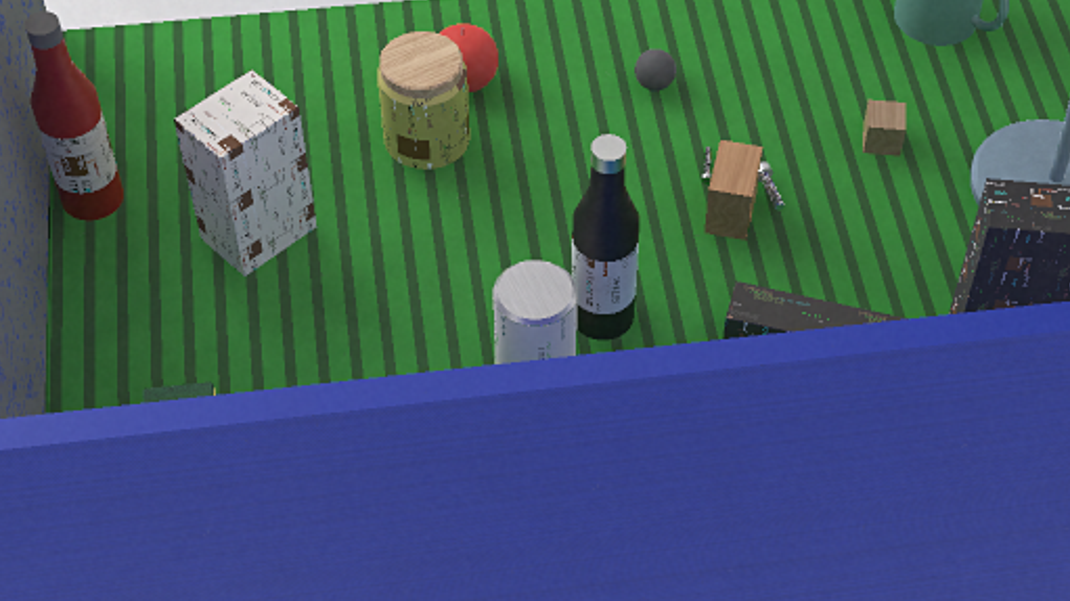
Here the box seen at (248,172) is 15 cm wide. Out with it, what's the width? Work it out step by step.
Real span = 15.0 cm (as stated)
So the width is 15.0 cm.
